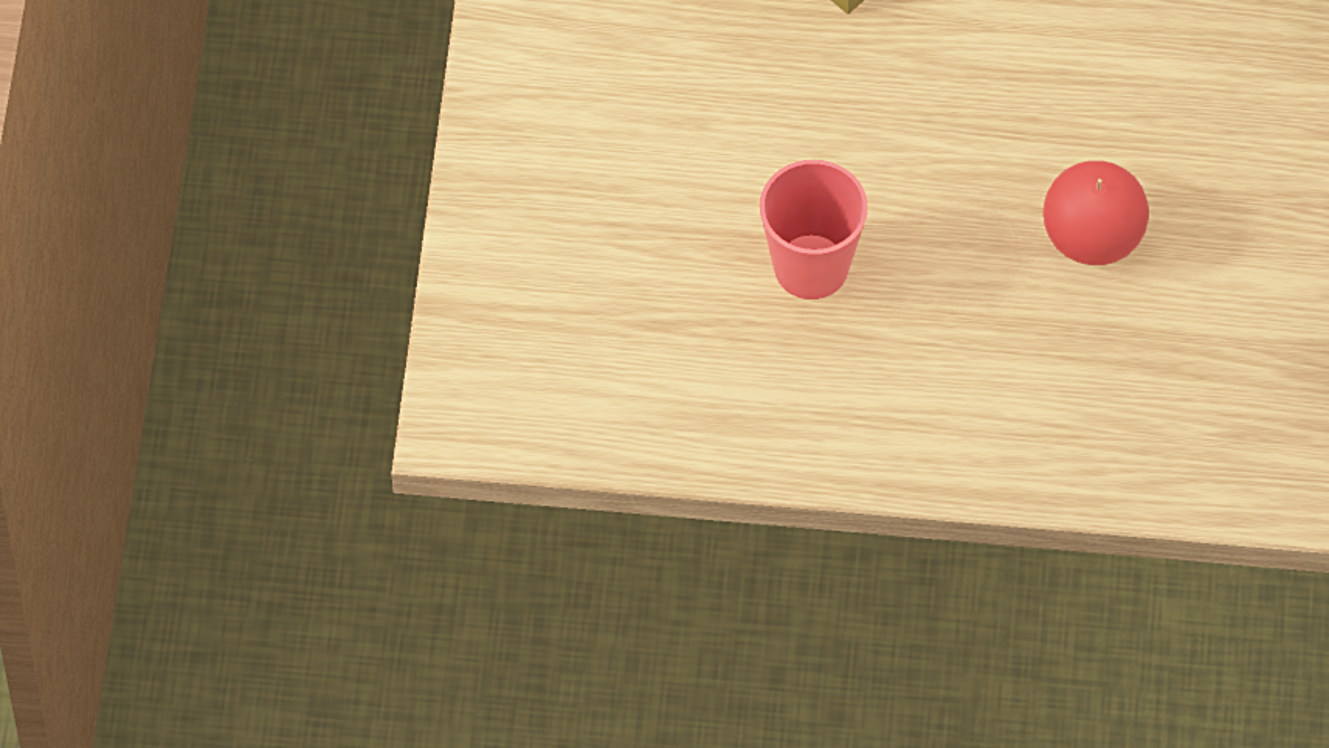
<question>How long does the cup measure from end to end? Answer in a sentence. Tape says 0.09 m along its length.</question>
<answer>The true length of the cup, not its pixel size, is 0.09 m.</answer>
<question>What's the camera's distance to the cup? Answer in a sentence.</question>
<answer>The camera is separated from the cup by 4.34 m.</answer>
